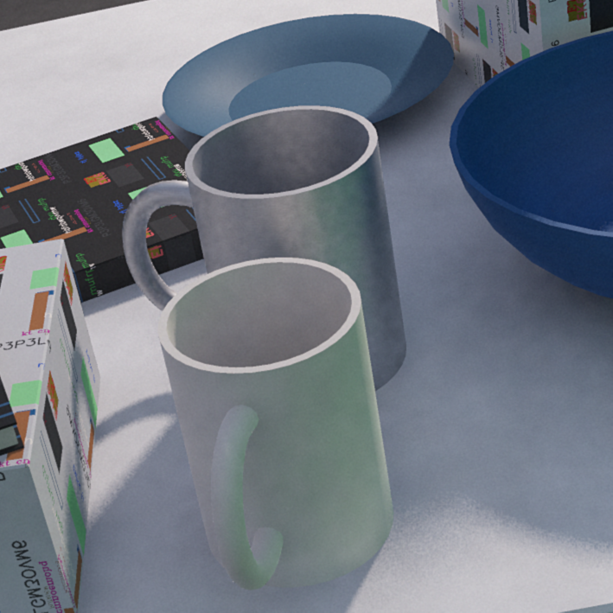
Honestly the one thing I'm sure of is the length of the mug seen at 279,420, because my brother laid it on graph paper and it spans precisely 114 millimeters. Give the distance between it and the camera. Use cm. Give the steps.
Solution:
True size ≈ 11.4 cm (given)
Edges: (246, 261), (323, 582)
Apparent size = √((323 - 246)² + (582 - 261)²) = 330 px
Focal length ≈ 1490 px
Depth = focal length × true size / apparent size = 1490 × 11.4 / 330 = 51.5 cm
